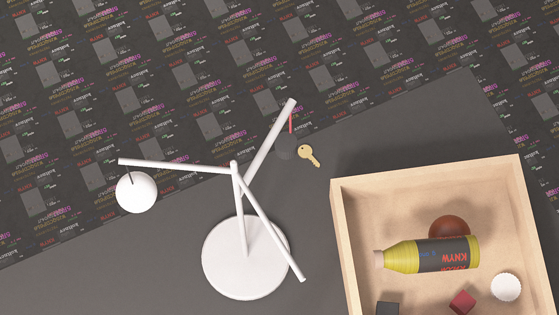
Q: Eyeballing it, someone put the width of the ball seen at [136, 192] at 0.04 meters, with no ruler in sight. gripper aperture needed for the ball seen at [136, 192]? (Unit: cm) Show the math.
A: Depth ≈ 157.9 cm
Edges: (115, 192), (157, 192)
Size in pixels = 157 - 115 = 42 px
Focal length ≈ 1170 px
Actual size = depth * size in pixels / focal length = 157.9 * 42 / 1170 = 5.7 cm
